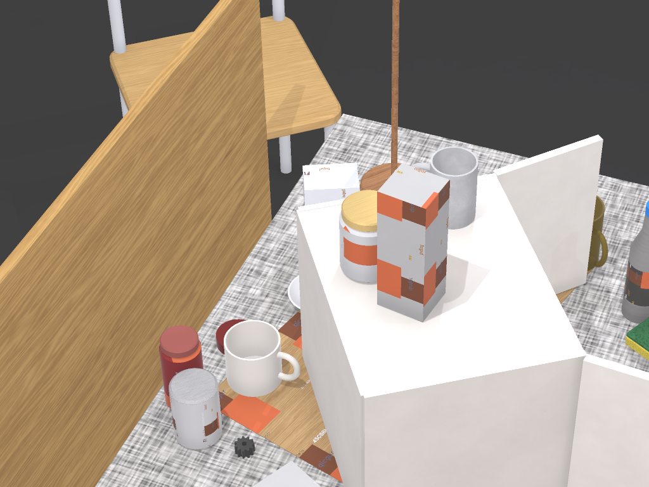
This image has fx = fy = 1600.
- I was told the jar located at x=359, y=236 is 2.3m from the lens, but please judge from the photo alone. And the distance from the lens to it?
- approx. 2.2m
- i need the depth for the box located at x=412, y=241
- approx. 2.11m
